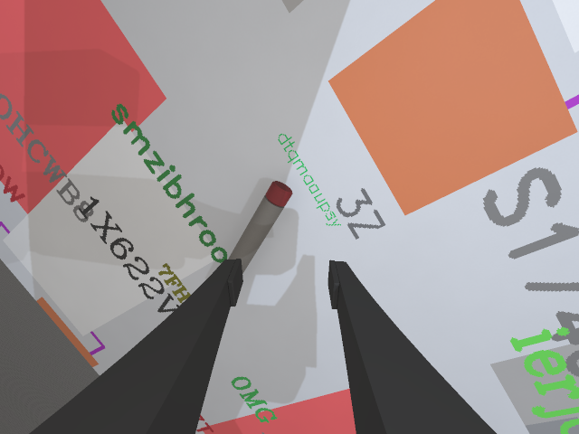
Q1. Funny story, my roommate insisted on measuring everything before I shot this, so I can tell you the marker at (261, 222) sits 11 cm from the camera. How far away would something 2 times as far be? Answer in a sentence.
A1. It works out to 22 cm.

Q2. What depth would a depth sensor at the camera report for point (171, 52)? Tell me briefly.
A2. 10.7 cm.

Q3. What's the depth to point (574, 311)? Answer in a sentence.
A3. That's 10.2 cm.

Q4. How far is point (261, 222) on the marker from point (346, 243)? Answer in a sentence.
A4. It comes to 3.9 cm.

